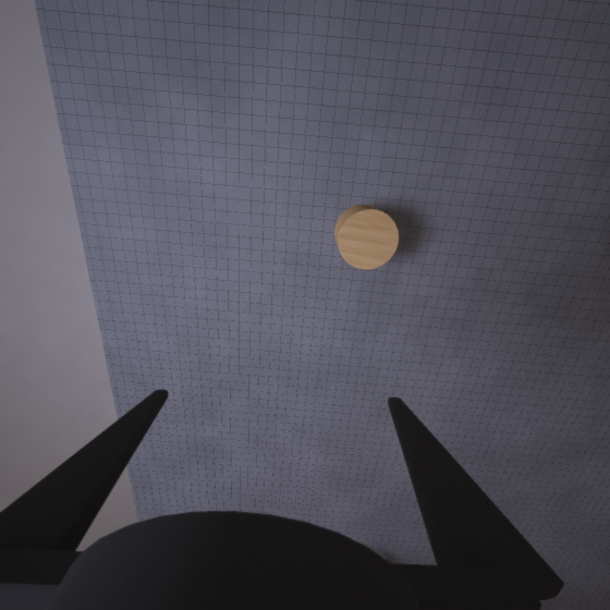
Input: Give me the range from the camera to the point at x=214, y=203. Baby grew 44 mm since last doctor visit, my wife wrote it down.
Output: about 236 mm
